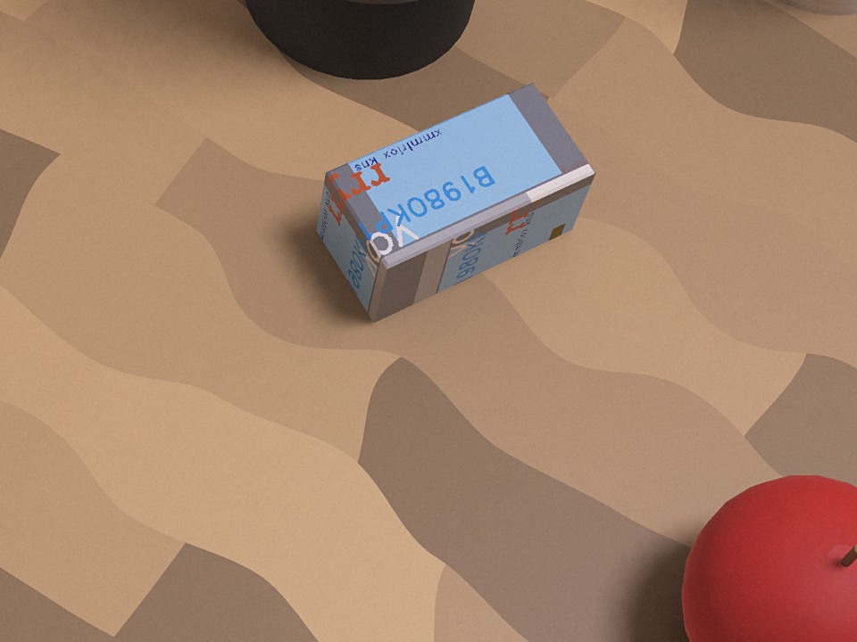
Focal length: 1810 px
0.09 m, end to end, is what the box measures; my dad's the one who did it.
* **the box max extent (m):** 0.09
